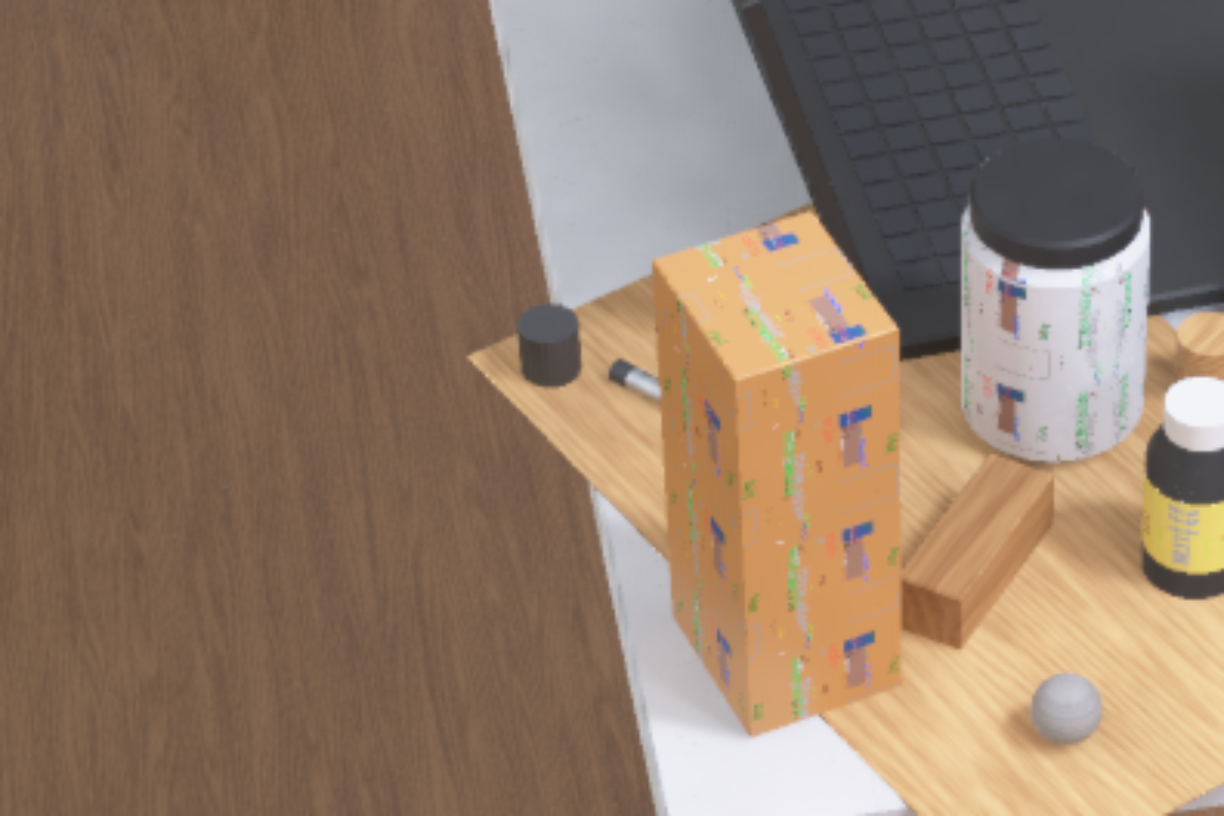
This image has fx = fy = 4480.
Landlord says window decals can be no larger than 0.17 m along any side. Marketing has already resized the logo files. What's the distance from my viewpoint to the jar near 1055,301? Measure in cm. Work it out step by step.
Actual span ~ 7.5 cm
Edges: (962, 301), (1145, 301)
Span in the image = 1145 - 962 = 183 px
Depth = focal length * actual span / span in the image = 4480 * 7.5 / 183 = 183.6 cm
